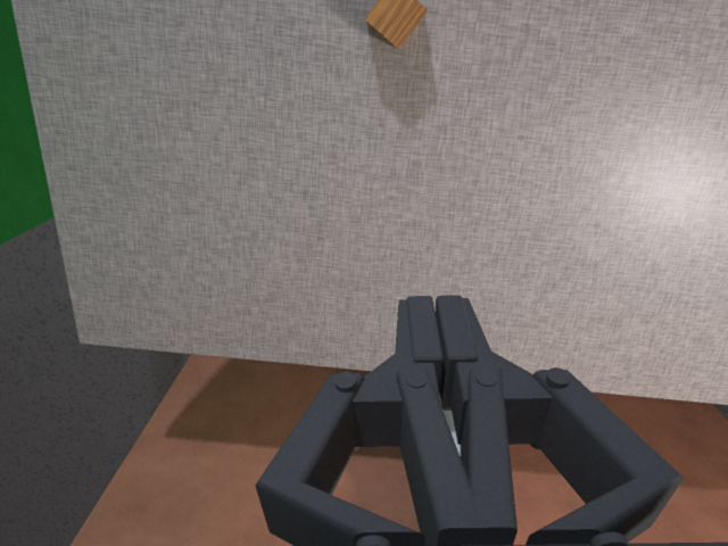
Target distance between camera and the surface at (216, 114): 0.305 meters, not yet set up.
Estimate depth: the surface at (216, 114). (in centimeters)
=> 36.6
